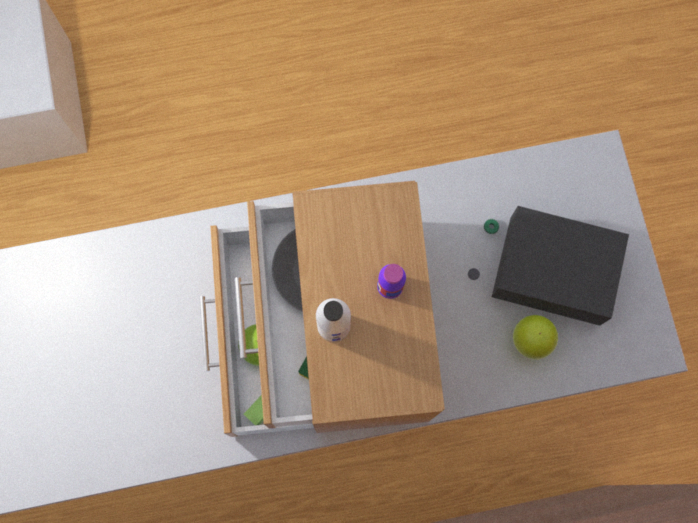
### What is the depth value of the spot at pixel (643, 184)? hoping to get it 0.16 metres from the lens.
About 2.8 metres

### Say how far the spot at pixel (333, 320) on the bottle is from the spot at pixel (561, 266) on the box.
About 0.55 metres

